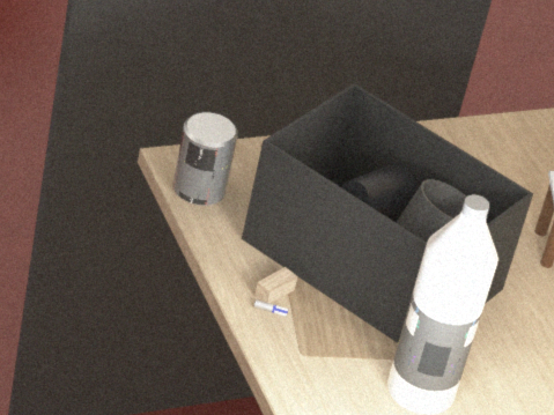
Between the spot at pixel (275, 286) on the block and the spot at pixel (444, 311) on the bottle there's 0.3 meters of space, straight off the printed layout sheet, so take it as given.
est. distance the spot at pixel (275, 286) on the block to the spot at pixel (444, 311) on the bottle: 0.3 meters
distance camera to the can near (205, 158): 3.1 meters
